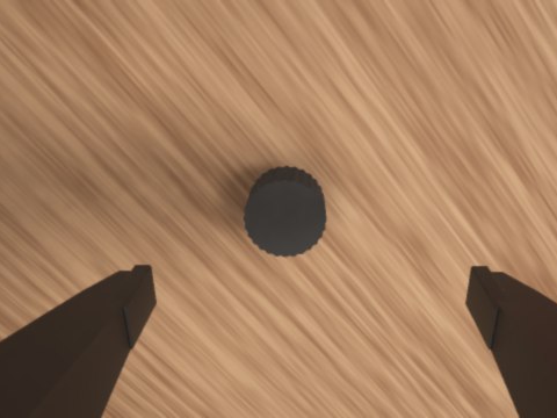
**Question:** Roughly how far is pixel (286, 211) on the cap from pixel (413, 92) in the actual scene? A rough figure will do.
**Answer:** 7 centimetres.

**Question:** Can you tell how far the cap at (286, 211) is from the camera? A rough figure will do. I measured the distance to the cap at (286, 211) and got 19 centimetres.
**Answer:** 19 centimetres.

